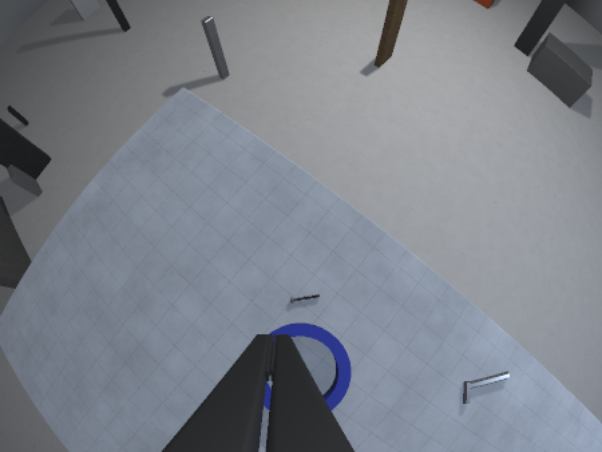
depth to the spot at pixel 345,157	1.373 meters
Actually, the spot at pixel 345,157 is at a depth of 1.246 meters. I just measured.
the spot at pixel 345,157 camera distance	1.246 meters
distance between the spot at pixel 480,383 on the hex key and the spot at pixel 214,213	0.338 meters
